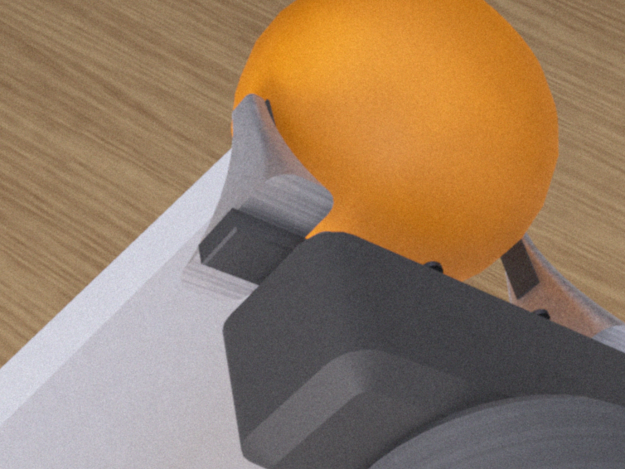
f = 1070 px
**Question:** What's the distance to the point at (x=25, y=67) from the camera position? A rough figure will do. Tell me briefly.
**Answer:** 172 centimetres, roughly.

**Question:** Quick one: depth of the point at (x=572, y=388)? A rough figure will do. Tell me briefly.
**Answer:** Roughly 22 centimetres.

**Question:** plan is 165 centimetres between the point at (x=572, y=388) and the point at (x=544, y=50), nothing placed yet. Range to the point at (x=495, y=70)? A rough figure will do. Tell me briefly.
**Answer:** Somewhere near 24 centimetres.

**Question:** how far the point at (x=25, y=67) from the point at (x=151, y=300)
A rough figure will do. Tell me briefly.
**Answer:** Estimated: 131 centimetres.

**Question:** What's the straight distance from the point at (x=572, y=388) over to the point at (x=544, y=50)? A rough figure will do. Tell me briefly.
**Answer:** Close to 158 centimetres.

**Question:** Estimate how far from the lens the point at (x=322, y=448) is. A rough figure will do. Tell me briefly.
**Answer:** Looks like 19 centimetres.

